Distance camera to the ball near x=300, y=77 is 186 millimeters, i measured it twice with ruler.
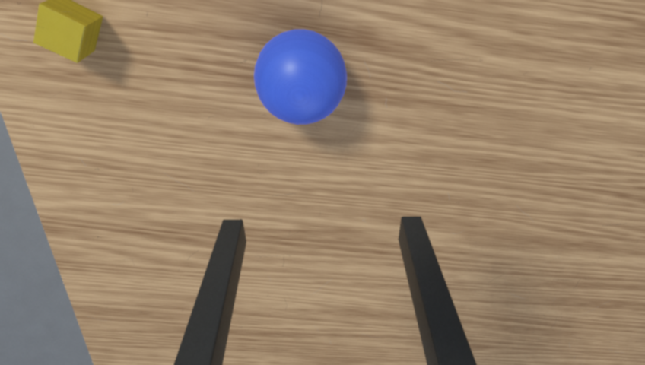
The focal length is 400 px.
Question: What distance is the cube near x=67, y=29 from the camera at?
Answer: 196 millimeters

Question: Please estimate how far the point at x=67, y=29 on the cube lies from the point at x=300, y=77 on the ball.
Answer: 117 millimeters

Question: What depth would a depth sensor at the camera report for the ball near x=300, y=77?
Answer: 186 millimeters

